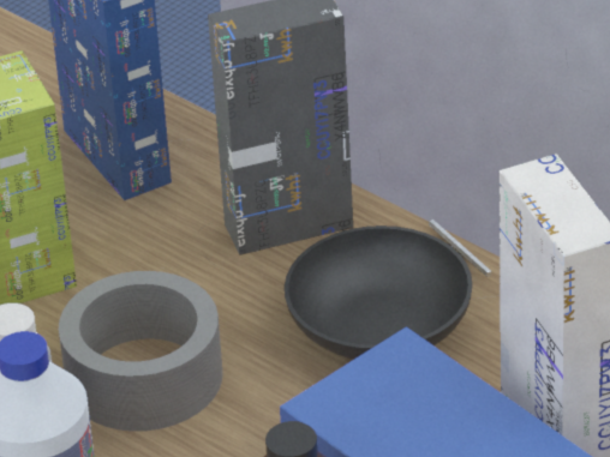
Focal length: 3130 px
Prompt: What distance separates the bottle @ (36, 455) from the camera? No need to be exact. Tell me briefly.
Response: 1.9 meters or so.

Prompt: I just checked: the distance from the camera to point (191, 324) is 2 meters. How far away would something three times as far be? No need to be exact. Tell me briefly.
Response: Going by the figure you gave, it's 6 meters.

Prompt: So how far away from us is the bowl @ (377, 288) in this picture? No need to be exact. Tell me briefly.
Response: It's 2.1 meters away.

